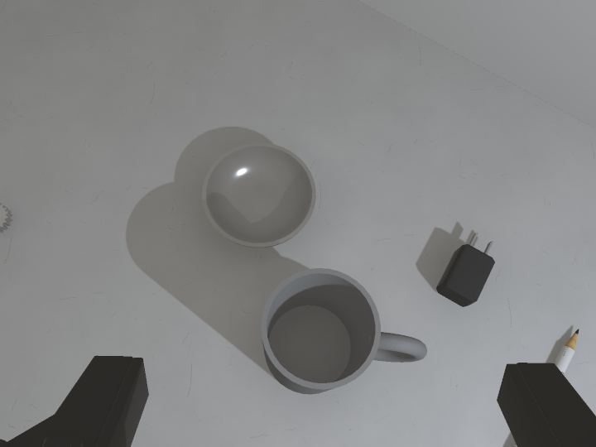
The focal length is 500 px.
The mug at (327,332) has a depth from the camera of 36.6 centimeters.
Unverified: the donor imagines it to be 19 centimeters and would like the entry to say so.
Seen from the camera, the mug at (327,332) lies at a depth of 36.6 centimeters.
